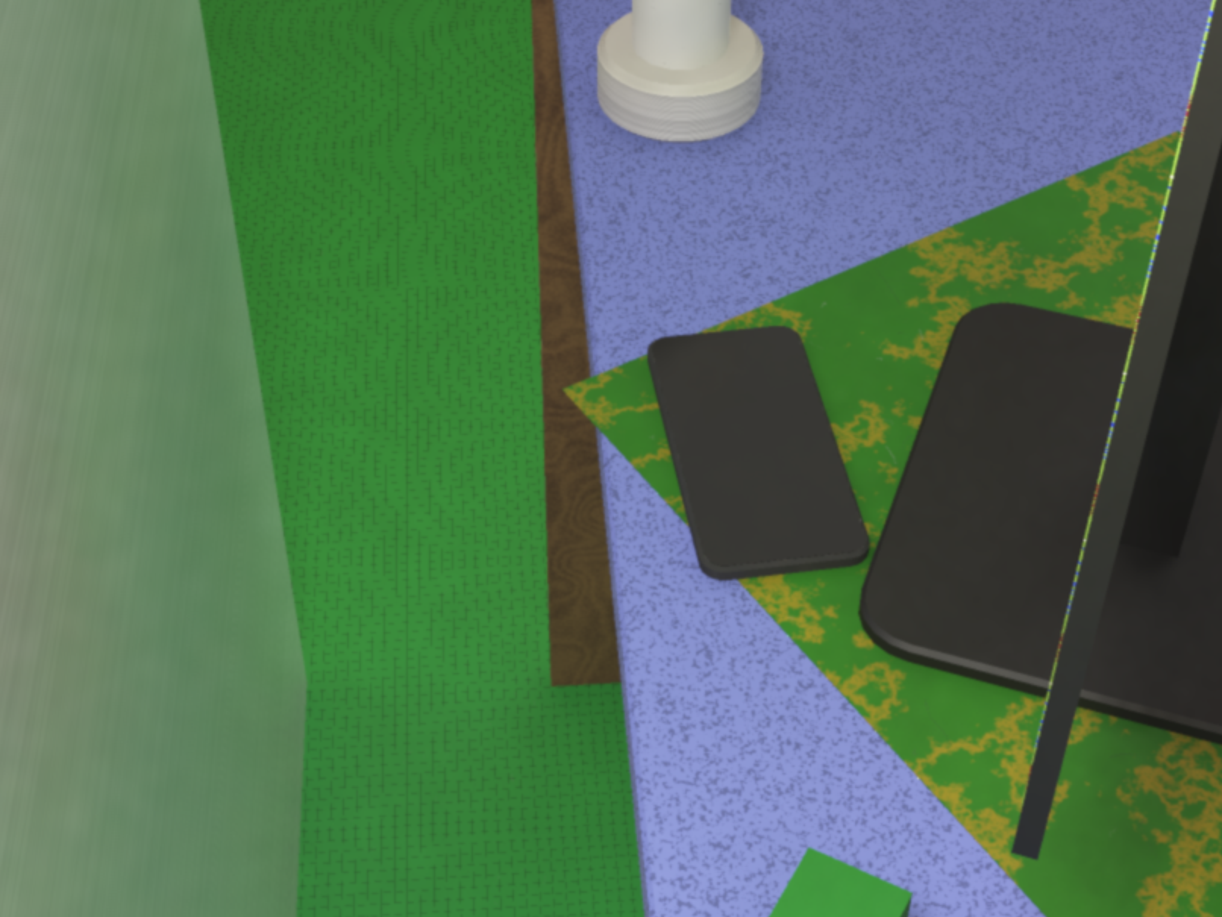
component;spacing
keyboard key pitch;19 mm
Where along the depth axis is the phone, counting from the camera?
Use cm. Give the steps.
True size ≈ 7.1 cm
Endpoints: (675, 472), (832, 432)
Apparent size = √((832 - 675)² + (472 - 432)²) = 162 px
Focal length ≈ 2020 px
Distance = focal length × true size / apparent size = 2020 × 7.1 / 162 = 88.5 cm
